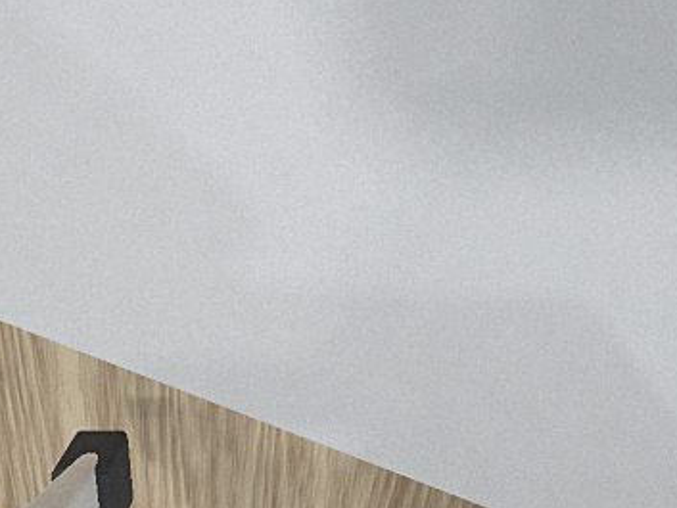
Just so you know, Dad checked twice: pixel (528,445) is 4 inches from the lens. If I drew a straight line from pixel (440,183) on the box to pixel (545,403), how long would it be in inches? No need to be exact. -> 1
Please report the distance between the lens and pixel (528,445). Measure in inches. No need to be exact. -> 4
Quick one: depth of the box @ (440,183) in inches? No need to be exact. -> 3
